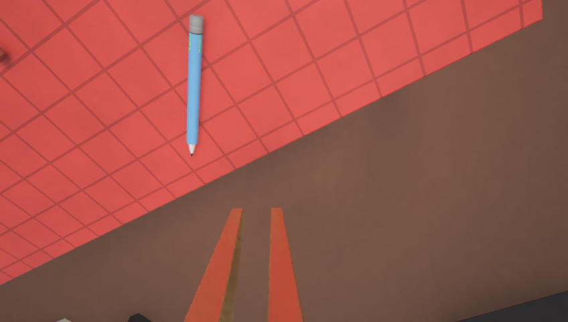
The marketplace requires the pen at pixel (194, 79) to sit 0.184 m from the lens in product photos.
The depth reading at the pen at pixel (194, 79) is 0.212 m.
